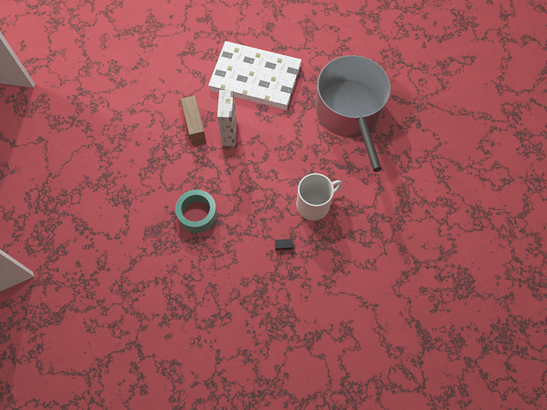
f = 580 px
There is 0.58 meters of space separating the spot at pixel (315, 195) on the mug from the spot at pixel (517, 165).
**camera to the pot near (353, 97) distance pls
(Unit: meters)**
1.72 meters.

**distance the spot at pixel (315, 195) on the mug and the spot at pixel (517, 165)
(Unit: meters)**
From what you told me, 0.58 meters.

